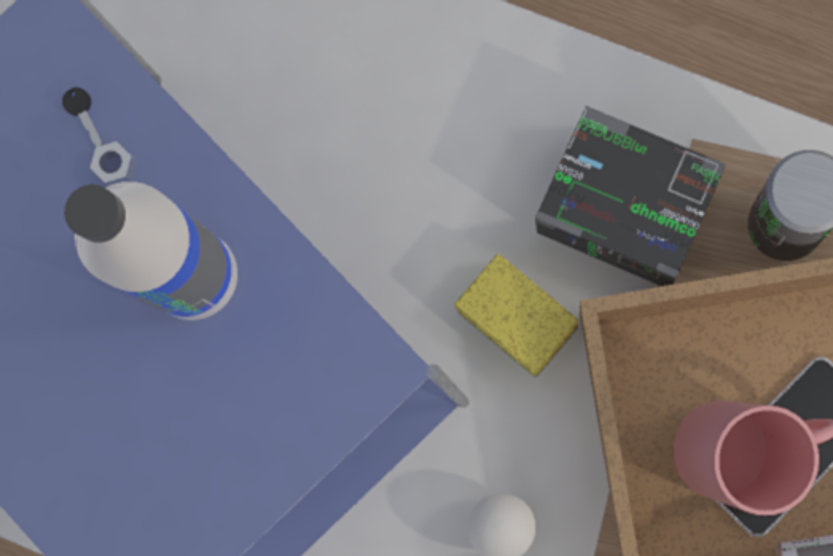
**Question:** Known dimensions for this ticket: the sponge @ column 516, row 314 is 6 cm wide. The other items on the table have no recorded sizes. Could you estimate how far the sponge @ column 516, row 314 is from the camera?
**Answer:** That's 112.7 cm.

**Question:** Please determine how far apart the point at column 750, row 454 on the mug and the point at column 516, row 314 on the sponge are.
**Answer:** It comes to 23.2 cm.

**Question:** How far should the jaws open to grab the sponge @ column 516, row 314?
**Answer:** That's given as 6 cm.

